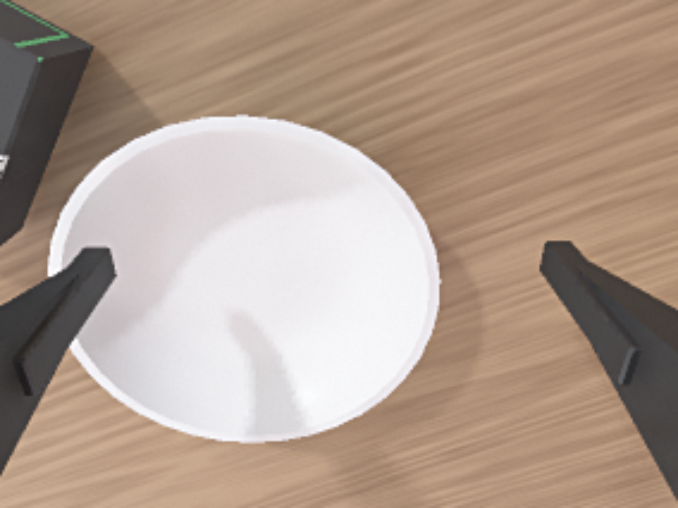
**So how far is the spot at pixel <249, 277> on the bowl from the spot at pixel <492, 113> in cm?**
About 8.6 cm.

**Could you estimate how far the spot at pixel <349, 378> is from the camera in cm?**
About 15.6 cm.

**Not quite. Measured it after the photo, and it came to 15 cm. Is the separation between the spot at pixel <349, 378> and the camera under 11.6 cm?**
No.

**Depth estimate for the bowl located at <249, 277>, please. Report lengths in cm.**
About 14.3 cm.

